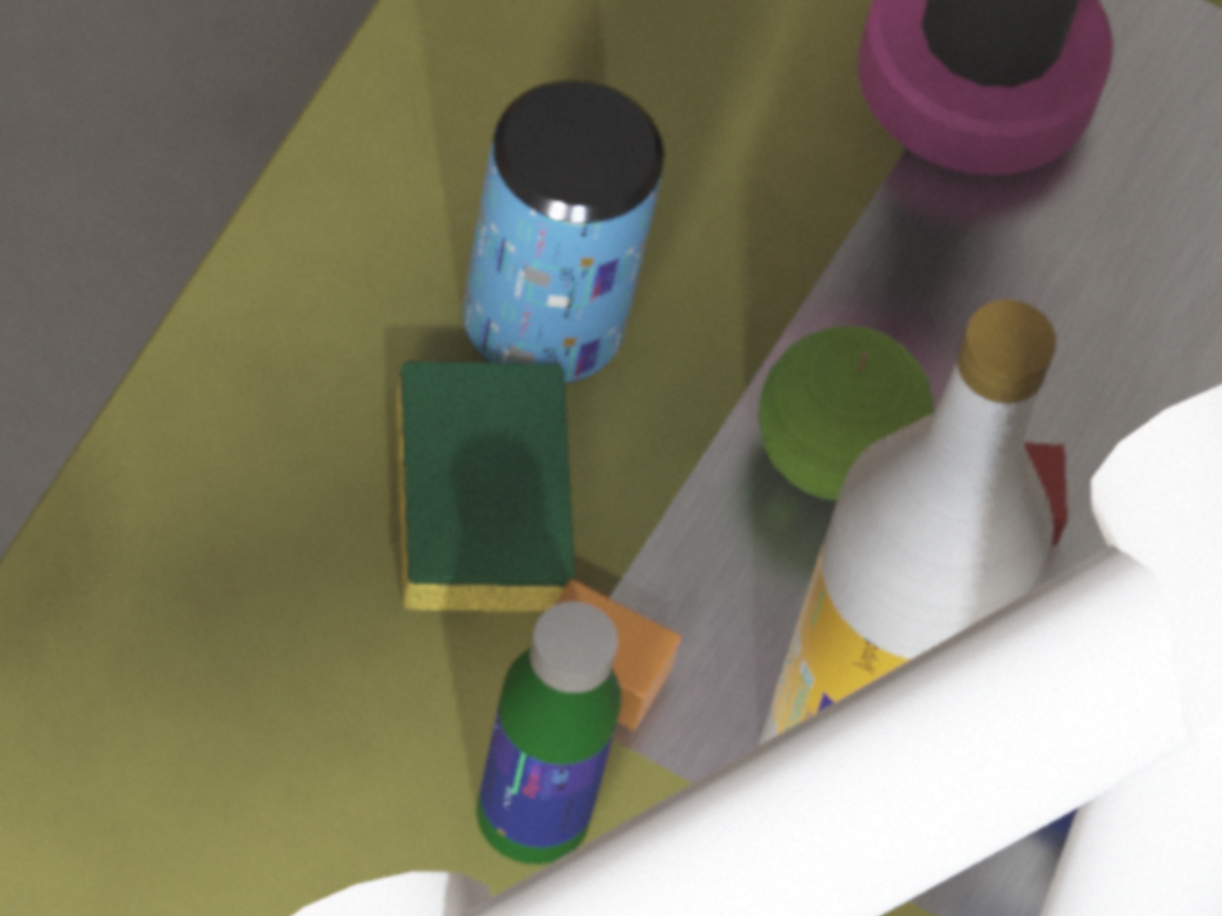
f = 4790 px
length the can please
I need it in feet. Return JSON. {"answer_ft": 0.4}
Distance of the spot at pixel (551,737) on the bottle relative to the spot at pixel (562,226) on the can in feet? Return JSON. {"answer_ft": 0.7}
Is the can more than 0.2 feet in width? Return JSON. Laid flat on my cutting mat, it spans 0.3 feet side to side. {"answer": true}
